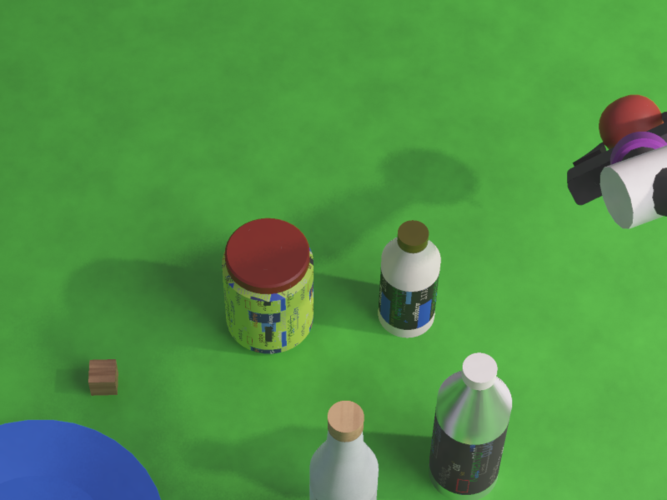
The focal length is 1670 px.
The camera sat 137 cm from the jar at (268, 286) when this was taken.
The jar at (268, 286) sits 137 cm from the camera.
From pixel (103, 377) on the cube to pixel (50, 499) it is 11 cm.
